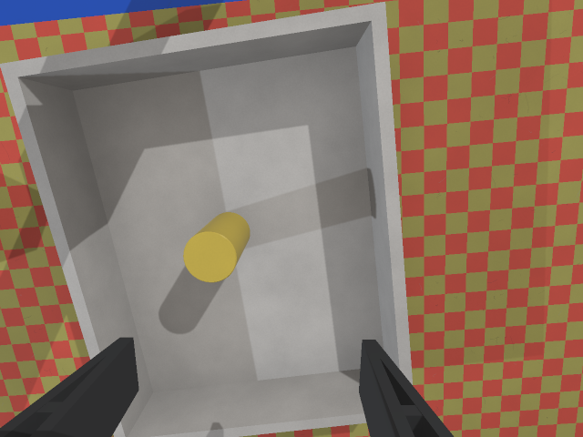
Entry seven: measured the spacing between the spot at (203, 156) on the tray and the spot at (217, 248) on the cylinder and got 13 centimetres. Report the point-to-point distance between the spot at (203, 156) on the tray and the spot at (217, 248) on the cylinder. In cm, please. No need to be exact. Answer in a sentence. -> A straight line from the spot at (203, 156) on the tray to the spot at (217, 248) on the cylinder would be 13 centimetres long.
